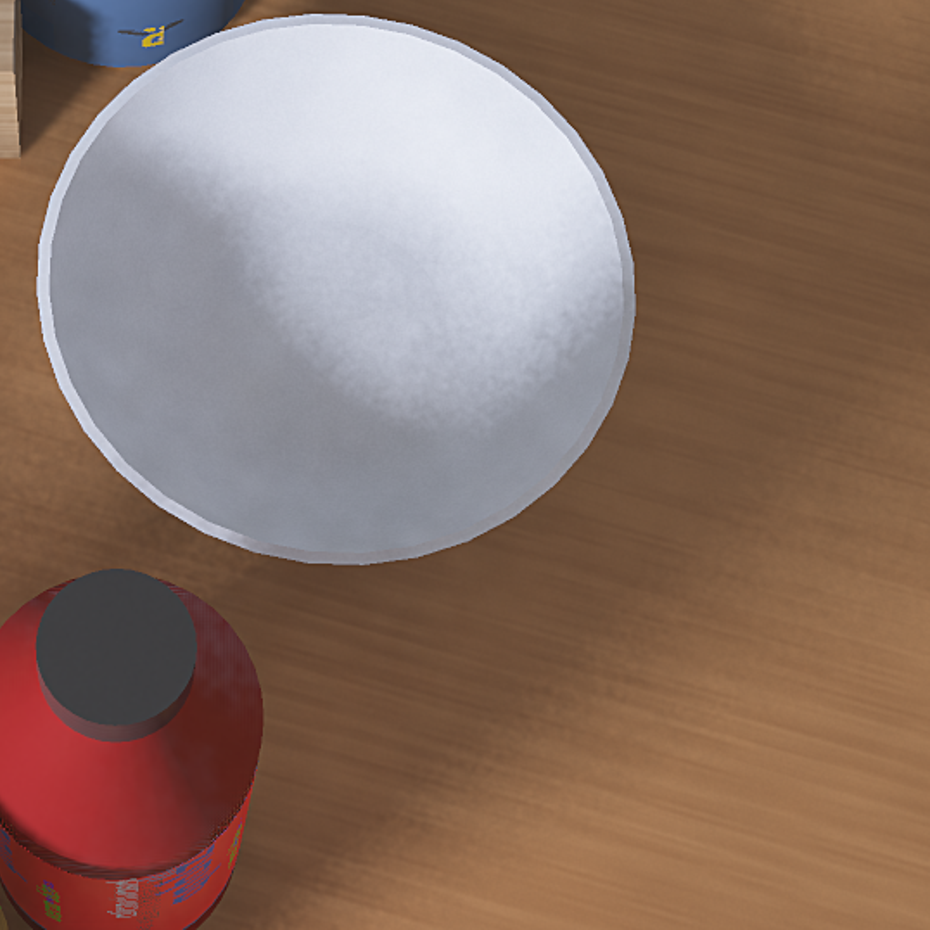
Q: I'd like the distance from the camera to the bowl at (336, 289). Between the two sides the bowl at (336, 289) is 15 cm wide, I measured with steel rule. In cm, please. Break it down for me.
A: True size = 15.0 cm, as given
Edges: (44, 230), (630, 348)
Size in pixels = sqrt((630 - 44)^2 + (348 - 230)^2) = 598 px
Focal length ≈ 2670 px
Distance from the camera = focal length * true size / size in pixels = 2670 * 15.0 / 598 = 67.0 cm
